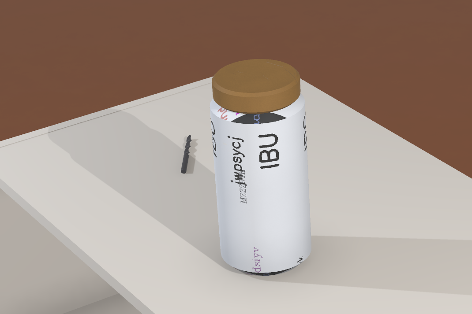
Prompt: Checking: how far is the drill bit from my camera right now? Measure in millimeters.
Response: 1312 mm

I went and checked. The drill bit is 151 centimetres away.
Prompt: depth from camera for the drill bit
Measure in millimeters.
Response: 1510 mm

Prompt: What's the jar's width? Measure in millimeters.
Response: 71 mm

